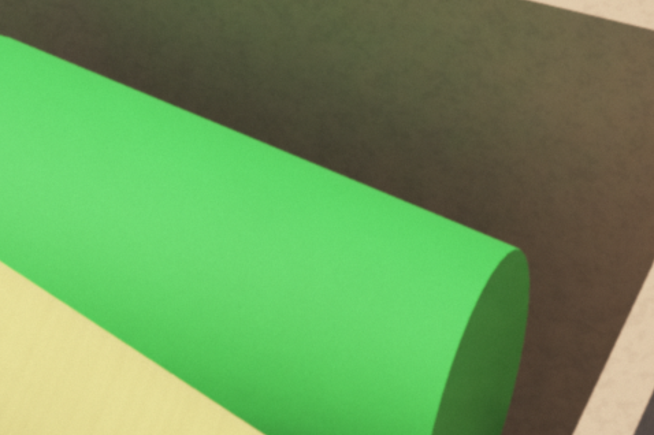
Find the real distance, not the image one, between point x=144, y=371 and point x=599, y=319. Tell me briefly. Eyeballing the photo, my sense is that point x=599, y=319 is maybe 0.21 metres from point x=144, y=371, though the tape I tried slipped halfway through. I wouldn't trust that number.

Estimated: 0.162 metres.

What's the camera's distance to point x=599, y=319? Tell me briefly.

Looks like 0.762 metres.

